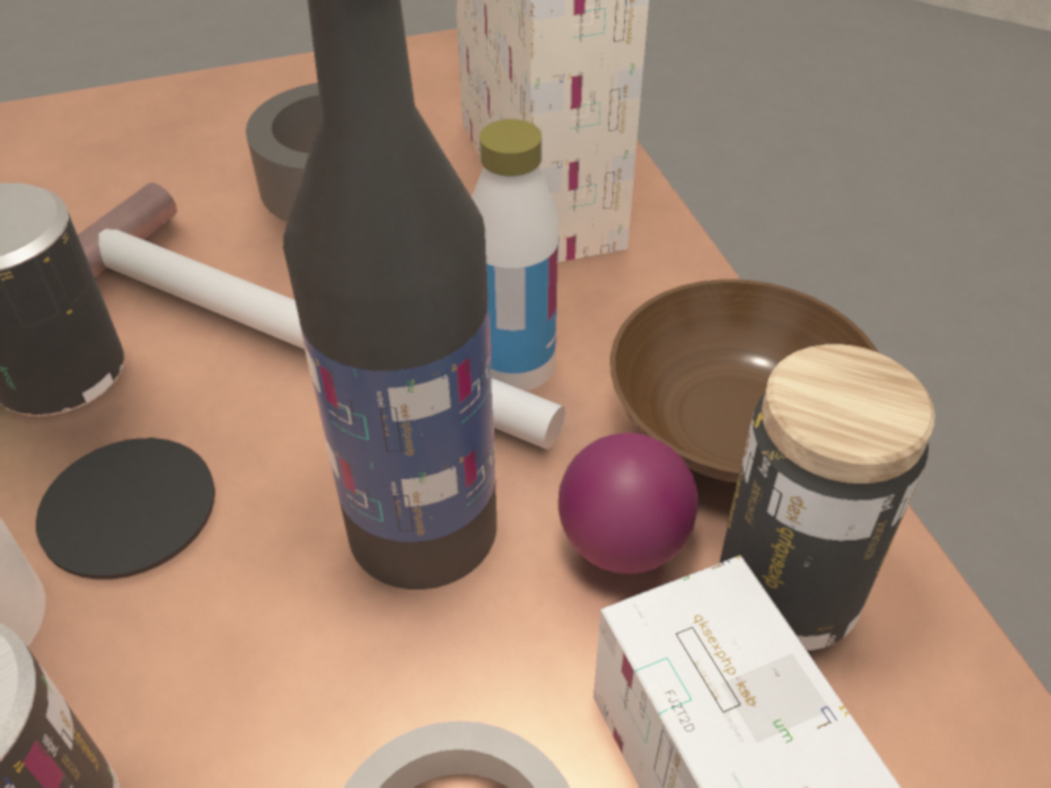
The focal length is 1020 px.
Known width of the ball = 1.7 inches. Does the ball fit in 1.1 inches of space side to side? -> No.
